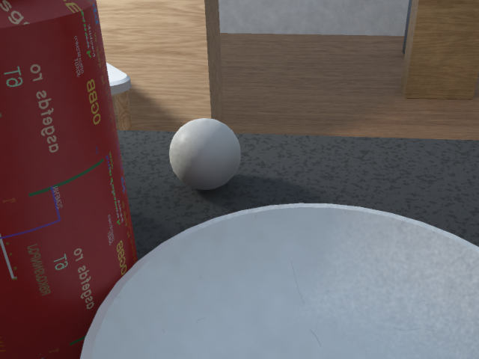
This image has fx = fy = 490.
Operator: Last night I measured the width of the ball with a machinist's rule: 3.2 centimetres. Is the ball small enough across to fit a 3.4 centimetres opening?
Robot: Yes.
